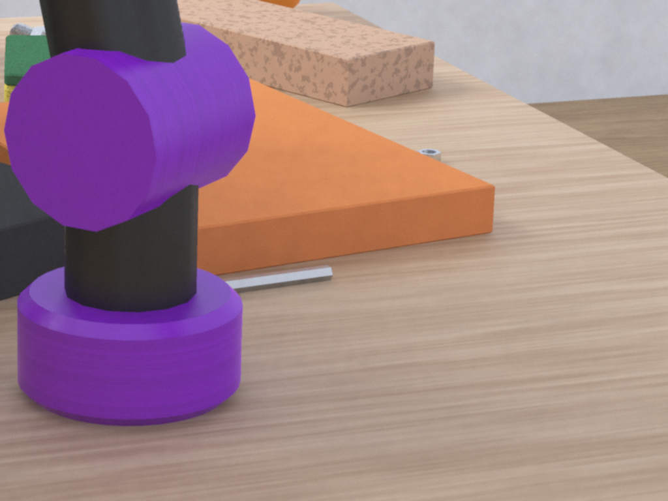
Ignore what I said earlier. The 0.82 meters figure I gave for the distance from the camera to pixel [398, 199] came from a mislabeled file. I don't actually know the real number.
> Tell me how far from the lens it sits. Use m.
0.929
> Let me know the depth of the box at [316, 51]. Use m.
1.161
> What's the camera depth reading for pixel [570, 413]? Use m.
0.769
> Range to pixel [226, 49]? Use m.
0.757
